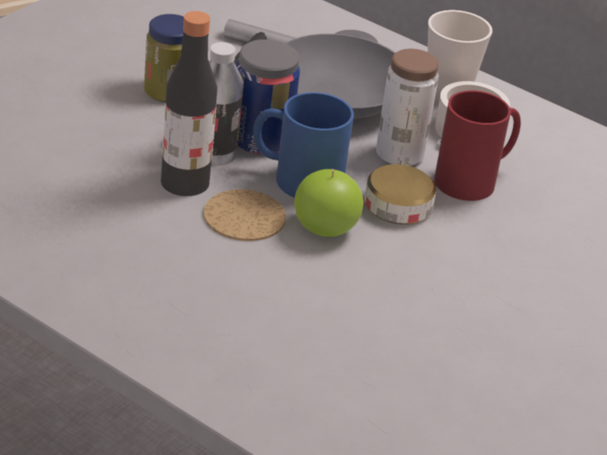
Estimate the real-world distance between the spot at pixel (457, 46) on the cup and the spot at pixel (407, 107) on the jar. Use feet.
0.6
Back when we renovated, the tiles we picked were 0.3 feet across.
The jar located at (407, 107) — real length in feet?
0.5
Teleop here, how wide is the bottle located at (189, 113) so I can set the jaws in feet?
0.2
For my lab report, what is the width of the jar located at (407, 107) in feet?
0.2
